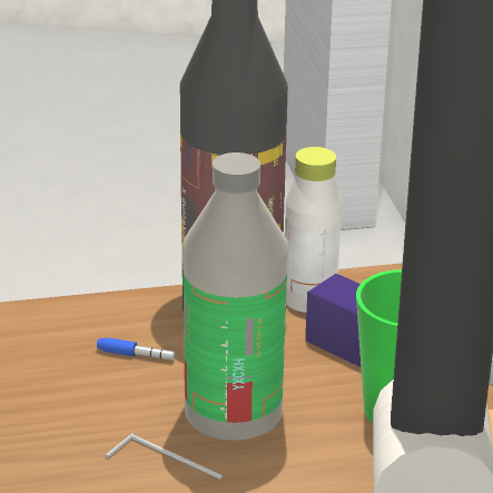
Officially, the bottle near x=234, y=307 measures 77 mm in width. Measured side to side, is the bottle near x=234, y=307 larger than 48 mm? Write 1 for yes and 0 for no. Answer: 1
